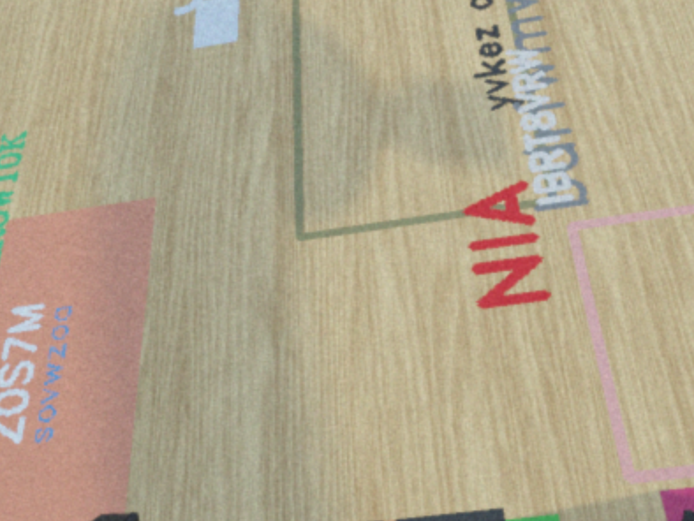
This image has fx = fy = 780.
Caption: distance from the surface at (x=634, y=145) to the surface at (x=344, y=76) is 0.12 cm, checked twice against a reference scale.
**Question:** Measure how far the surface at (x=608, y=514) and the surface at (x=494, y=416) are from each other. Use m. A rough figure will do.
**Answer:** Approx. 0.05 metres

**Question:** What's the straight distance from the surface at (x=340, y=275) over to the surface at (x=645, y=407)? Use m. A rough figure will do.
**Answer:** Approx. 0.11 metres

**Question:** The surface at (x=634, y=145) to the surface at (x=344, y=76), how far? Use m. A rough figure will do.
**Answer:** That 0.12 cm doesn't fit this picture. I'd estimate 0.12 metres.

